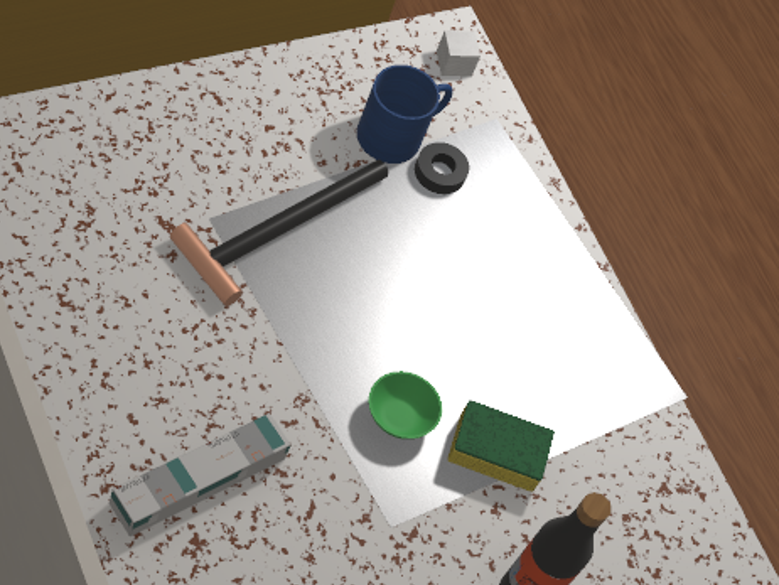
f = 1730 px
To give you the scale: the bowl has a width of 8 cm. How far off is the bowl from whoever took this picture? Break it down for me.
Physical size = 8.0 cm (your figure)
Opposite edges: (370, 405), (440, 405)
Size in pixels = 440 − 370 = 70 px
Distance from the camera = focal length × physical size ÷ size in pixels = 1730 × 8.0 ÷ 70 = 197.7 cm
